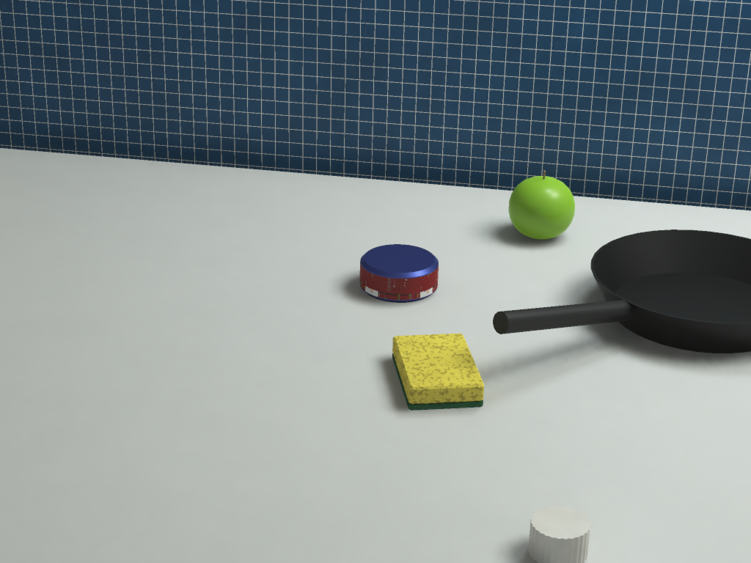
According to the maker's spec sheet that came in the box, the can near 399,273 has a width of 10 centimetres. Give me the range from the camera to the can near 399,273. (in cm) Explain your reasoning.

Physical size = 10.0 cm (your figure)
Edge pixels: (360, 273), (438, 273)
Apparent size = 438 - 360 = 78 px
Focal length: about 1470 px
Depth = focal length * physical size / apparent size = 1470 * 10.0 / 78 = 188.5 cm
